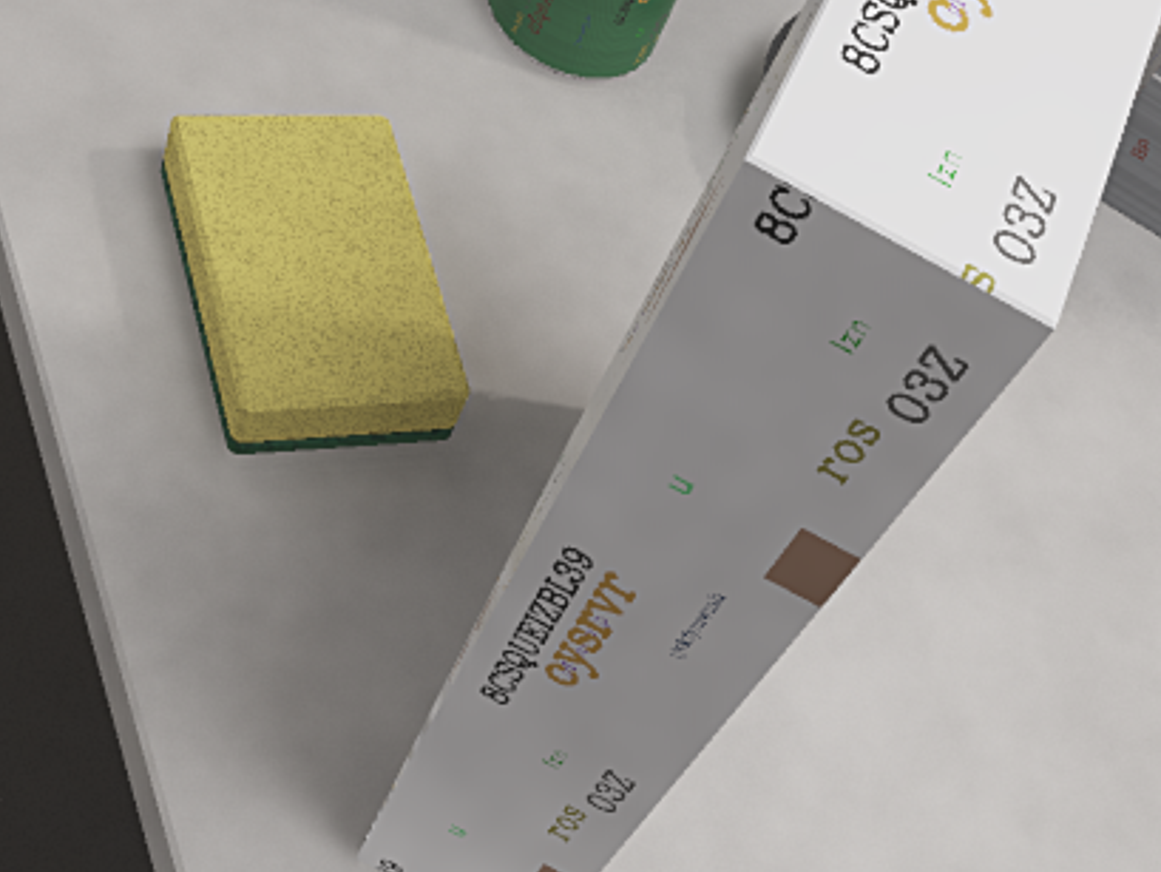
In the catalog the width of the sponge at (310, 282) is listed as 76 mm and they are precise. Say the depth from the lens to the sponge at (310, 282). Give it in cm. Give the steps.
Real size ~ 7.6 cm (your figure)
Edges: (193, 306), (427, 250)
Size in pixels = sqrt((427 - 193)**2 + (306 - 250)**2) = 241 px
Focal length ~ 2030 px
Distance = focal length * real size / size in pixels = 2030 * 7.6 / 241 = 64.0 cm
